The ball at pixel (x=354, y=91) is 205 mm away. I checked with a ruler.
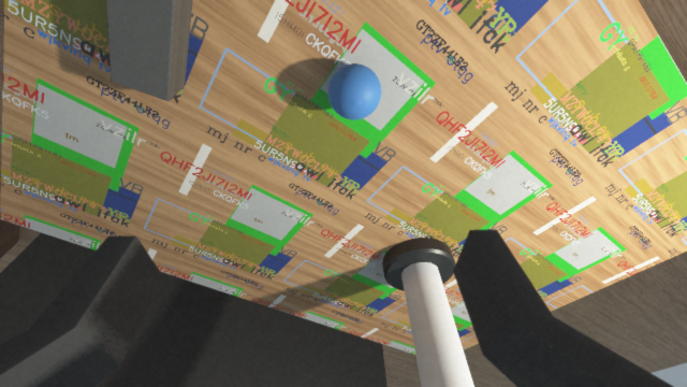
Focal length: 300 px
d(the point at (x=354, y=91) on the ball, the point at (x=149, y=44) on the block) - 134 mm
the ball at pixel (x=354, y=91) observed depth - 205 mm
